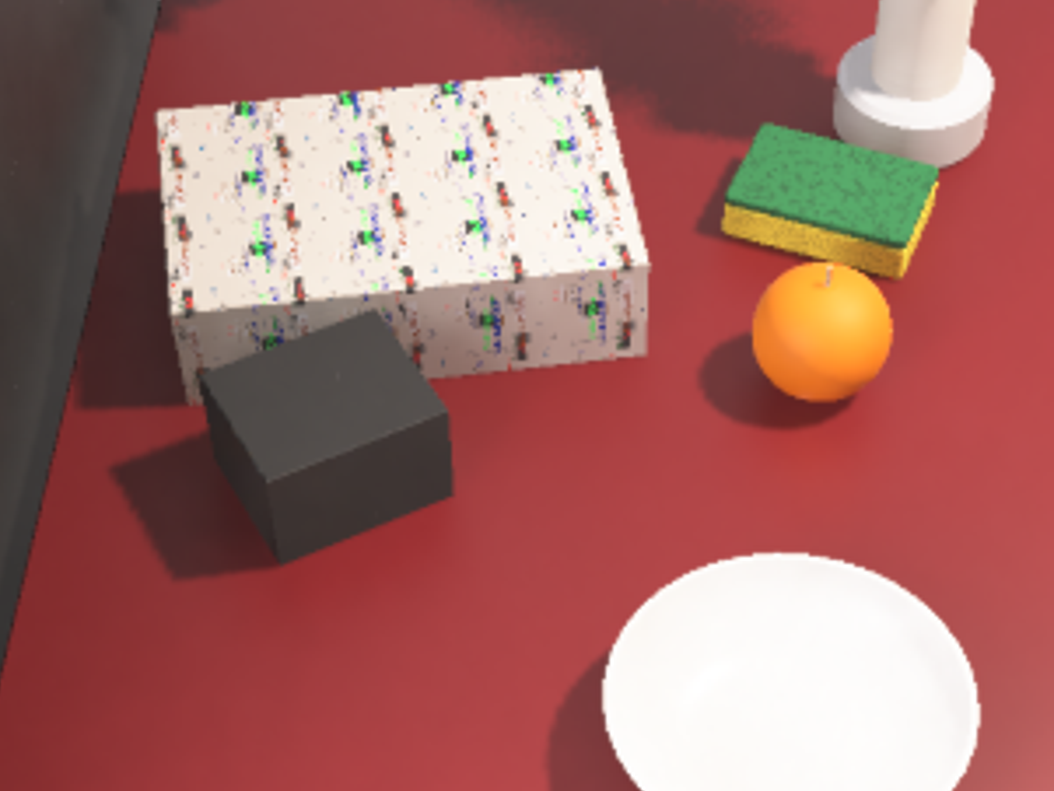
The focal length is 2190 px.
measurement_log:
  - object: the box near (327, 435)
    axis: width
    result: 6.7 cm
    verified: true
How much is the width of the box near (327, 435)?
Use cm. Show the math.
True size = 6.7 cm (as stated)
There's nothing to calculate: the width is 6.7 cm.
